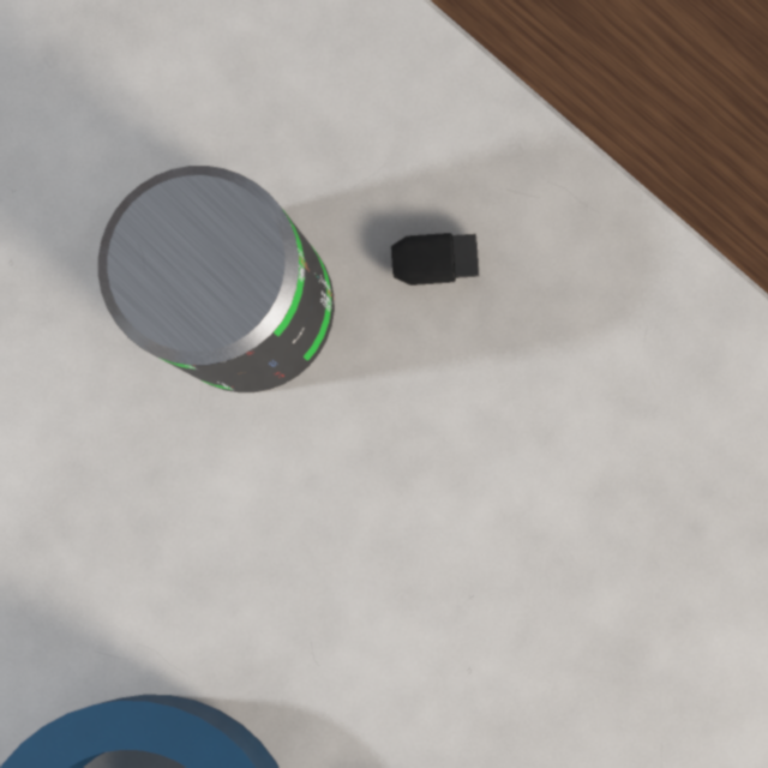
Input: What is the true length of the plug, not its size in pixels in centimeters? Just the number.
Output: 3.2
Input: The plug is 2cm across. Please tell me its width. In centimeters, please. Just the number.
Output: 2
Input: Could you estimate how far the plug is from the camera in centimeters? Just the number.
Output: 94.9
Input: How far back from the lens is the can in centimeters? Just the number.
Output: 82.9
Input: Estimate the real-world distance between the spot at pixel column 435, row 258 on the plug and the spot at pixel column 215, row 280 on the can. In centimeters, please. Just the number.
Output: 14
